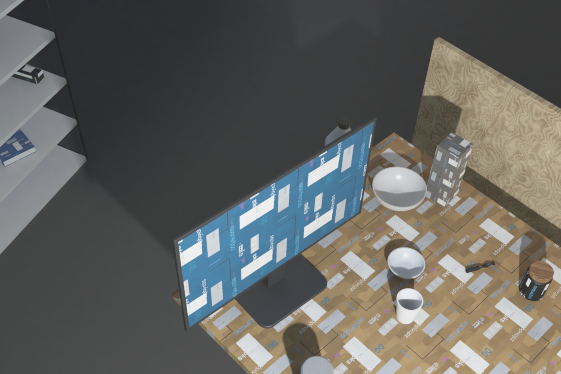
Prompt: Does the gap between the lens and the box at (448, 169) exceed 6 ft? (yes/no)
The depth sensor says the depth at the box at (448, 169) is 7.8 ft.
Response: Yes

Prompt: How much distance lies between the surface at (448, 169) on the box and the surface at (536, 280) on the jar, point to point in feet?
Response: Roughly 1.4 ft

